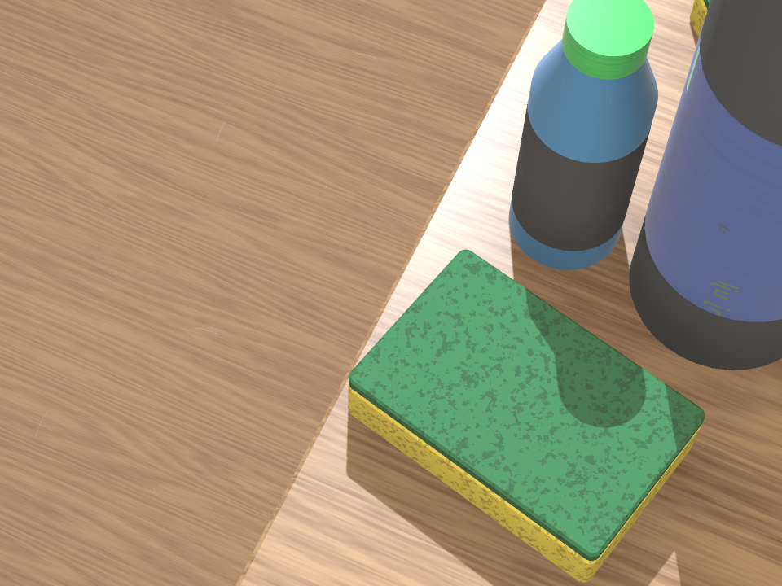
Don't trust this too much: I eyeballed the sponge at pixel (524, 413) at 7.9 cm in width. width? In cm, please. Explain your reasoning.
Distance from the camera ~ 63.0 cm
Edge pixels: (459, 493), (582, 326)
Span in pixels = sqrt((582 - 459)**2 + (493 - 326)**2) = 207 px
Focal length ~ 1700 px
Physical span = distance from the camera * span in pixels / focal length = 63.0 * 207 / 1700 = 7.7 cm
